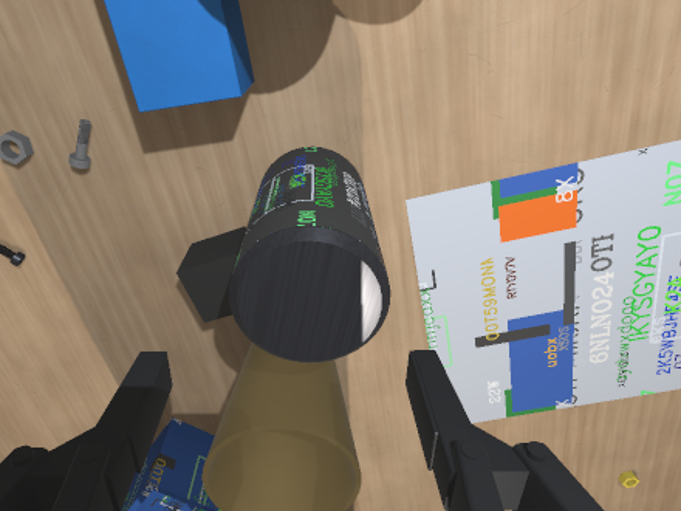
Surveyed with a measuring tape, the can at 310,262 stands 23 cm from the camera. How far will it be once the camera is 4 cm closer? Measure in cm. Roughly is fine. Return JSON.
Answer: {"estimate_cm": 19}
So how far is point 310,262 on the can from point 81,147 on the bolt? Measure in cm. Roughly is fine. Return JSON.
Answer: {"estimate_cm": 23}
